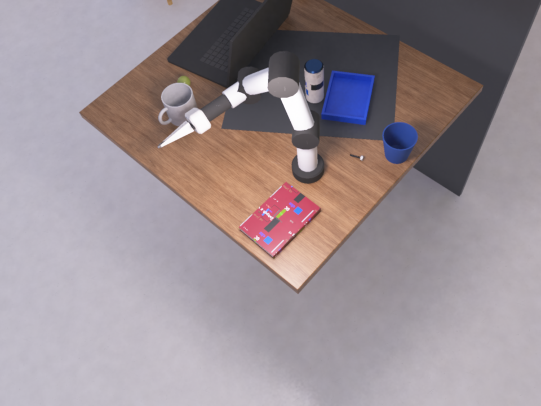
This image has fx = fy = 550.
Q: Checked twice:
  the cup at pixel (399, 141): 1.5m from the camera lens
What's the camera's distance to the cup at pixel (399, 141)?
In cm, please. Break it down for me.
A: Distance from the camera: about 150.0 cm (as stated)
Answer: 150.0 cm
